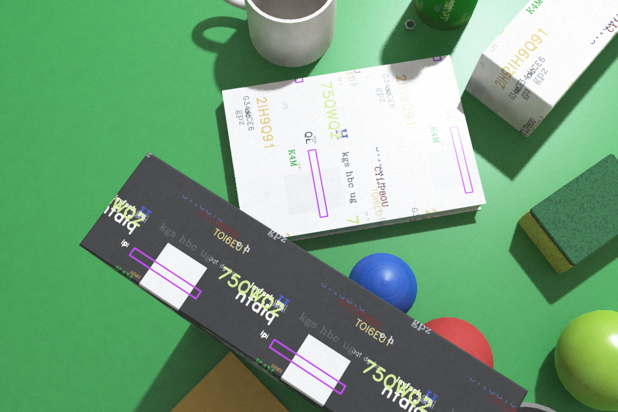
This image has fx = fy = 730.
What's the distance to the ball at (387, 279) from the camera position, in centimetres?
Roughly 56.7 cm.
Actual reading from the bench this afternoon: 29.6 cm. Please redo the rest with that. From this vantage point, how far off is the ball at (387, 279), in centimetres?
It's 29.6 cm away.
